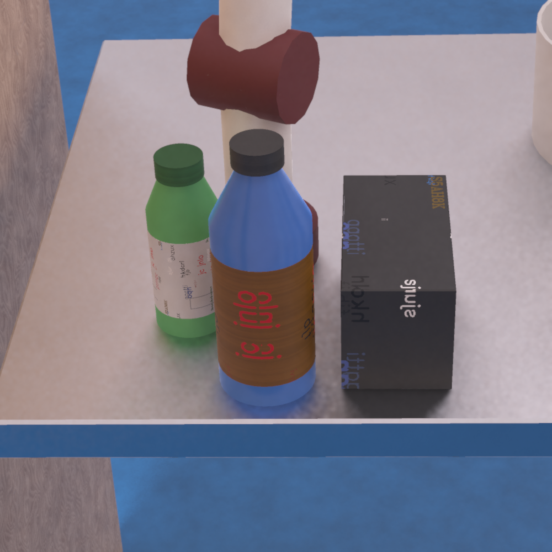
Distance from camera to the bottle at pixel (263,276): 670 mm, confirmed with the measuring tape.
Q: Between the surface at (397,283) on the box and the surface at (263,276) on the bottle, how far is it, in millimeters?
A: 69 mm.
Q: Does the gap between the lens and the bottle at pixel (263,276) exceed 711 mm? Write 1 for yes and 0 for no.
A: 0
